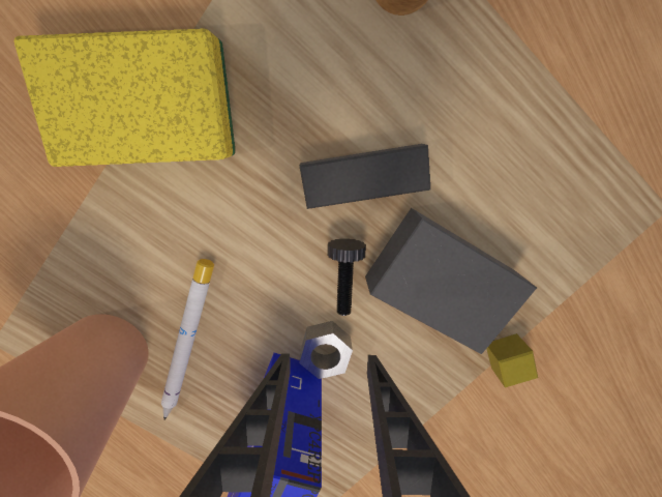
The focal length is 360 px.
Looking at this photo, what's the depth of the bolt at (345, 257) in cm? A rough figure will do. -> 21 cm.
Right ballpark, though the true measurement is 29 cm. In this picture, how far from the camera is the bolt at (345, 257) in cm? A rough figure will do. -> 29 cm.
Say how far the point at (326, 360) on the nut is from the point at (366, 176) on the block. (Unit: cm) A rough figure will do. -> 18 cm.
